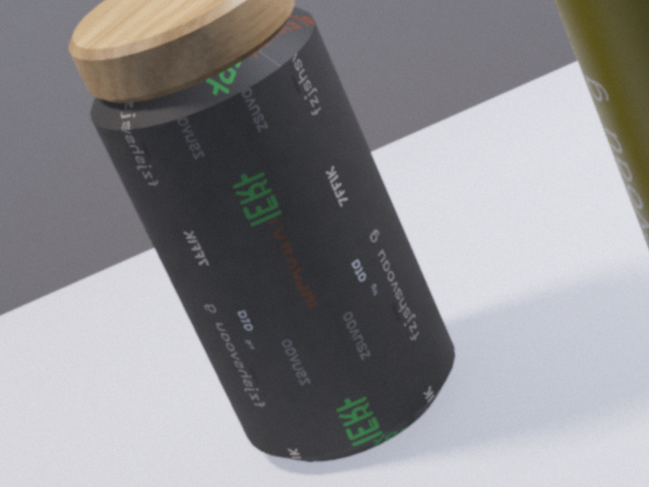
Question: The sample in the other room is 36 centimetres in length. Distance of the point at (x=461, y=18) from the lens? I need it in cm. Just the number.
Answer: 178.1

